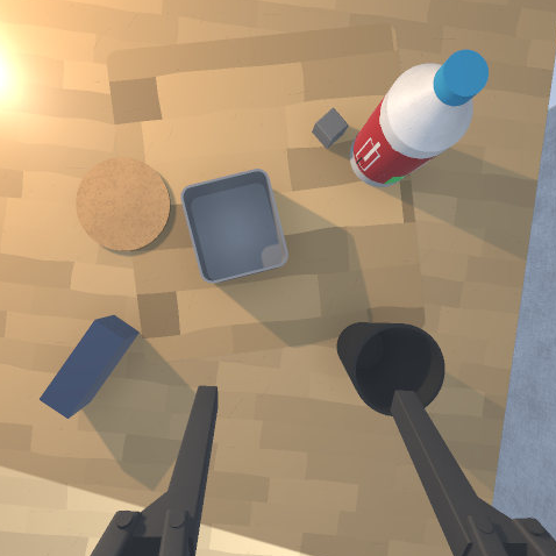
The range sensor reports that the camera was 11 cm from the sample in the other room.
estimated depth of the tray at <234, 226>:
38 cm
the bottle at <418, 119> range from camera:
27 cm
